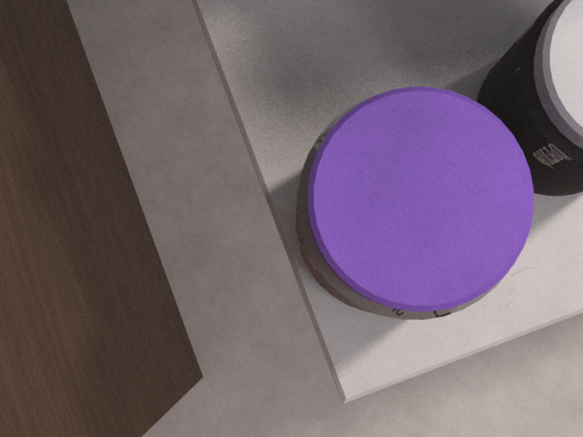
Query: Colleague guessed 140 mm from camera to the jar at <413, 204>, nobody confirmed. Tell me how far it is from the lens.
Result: 295 mm
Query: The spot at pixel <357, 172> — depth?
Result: 296 mm
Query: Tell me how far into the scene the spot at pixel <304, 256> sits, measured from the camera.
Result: 362 mm
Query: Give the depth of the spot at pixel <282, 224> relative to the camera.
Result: 412 mm
